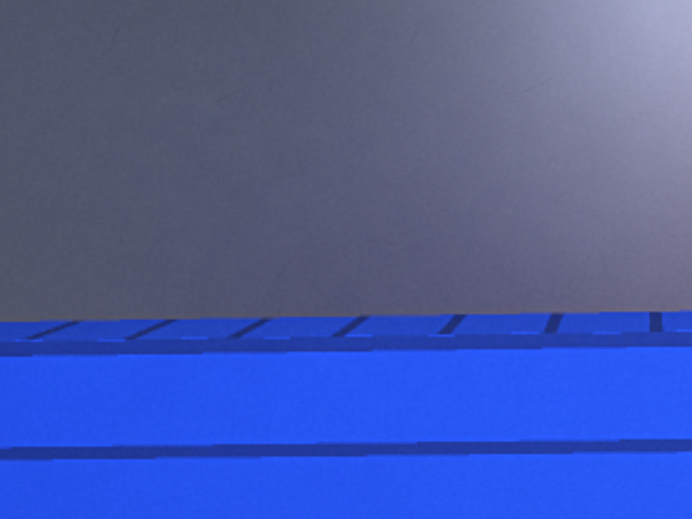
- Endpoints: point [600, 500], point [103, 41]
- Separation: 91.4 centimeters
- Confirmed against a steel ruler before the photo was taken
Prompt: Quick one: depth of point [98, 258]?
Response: 118.8 centimeters.

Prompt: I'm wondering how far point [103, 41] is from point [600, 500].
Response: 91.4 centimeters.

